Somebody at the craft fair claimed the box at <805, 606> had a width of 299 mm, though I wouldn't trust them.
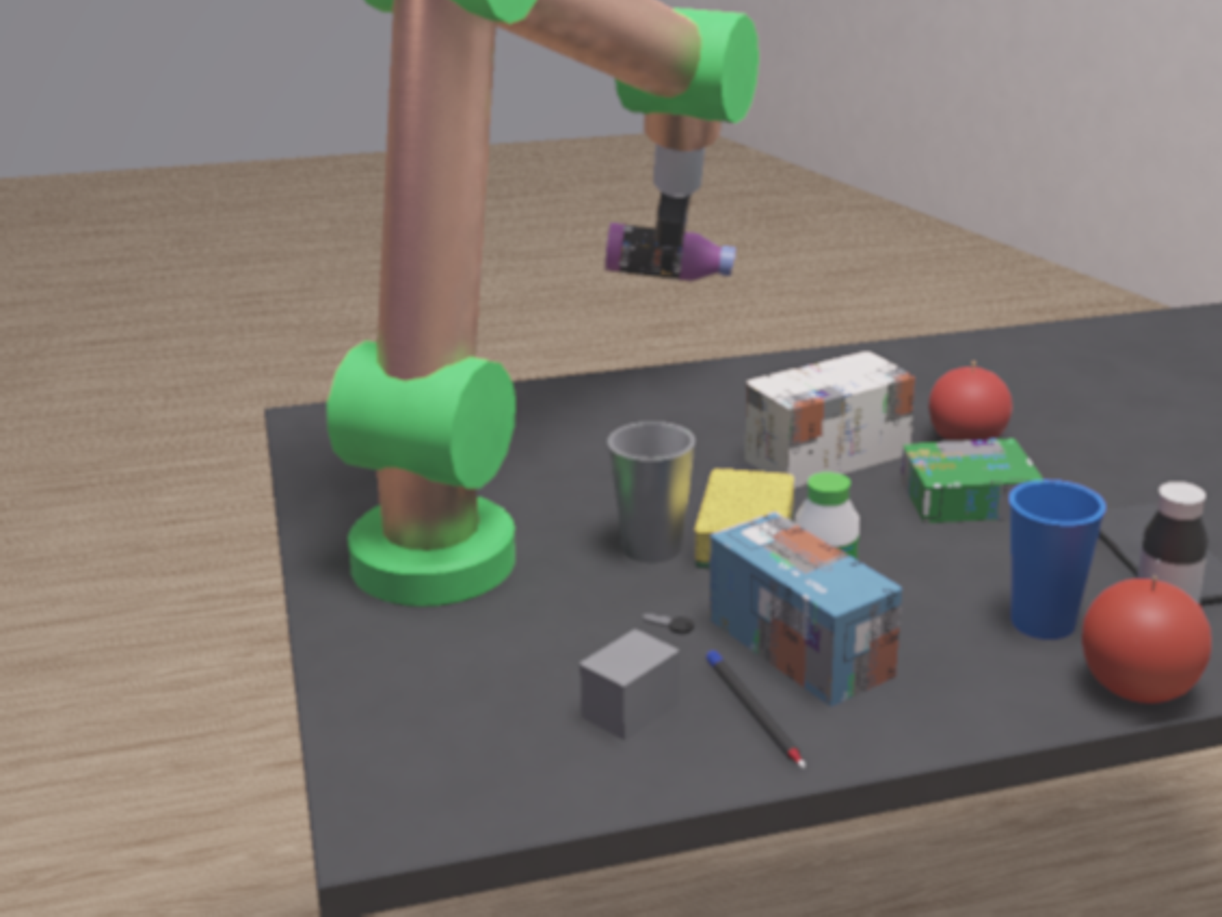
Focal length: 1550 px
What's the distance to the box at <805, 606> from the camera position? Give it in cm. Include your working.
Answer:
Real size ≈ 9.3 cm
Edges: (763, 659), (840, 551)
Apparent size = √((840 − 763)² + (659 − 551)²) = 133 px
Depth = focal length × real size ÷ apparent size = 1550 × 9.3 ÷ 133 = 108.4 cm
